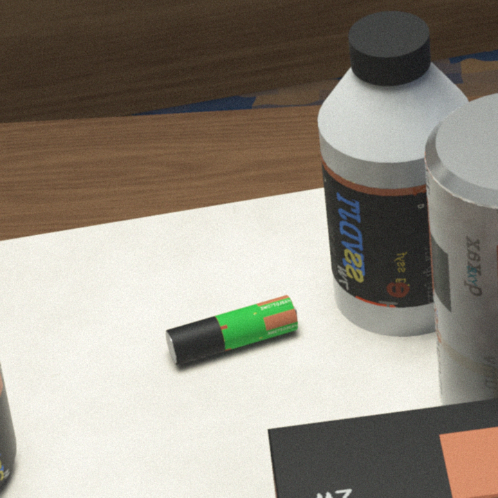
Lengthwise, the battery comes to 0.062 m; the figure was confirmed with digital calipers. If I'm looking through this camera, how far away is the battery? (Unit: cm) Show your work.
Physical span ≈ 6.2 cm (given)
Endpoints: (168, 348), (296, 310)
Span in the image = sqrt((296 - 168)^2 + (348 - 310)^2) = 134 px
Focal length ≈ 2660 px
Distance = focal length * physical span / span in the image = 2660 * 6.2 / 134 = 123.1 cm
